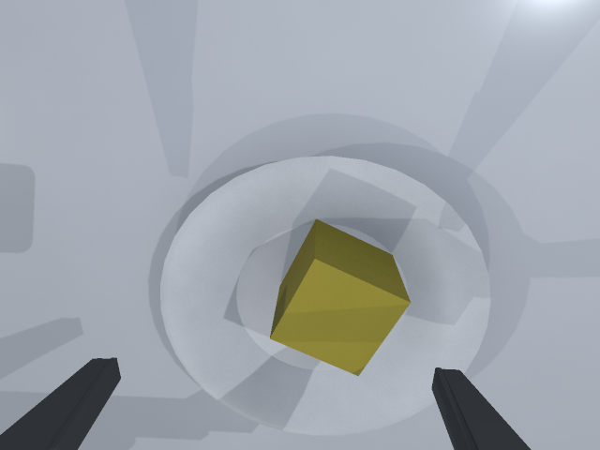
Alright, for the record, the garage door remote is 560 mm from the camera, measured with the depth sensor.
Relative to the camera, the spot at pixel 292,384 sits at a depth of 197 mm.
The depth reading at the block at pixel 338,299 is 136 mm.
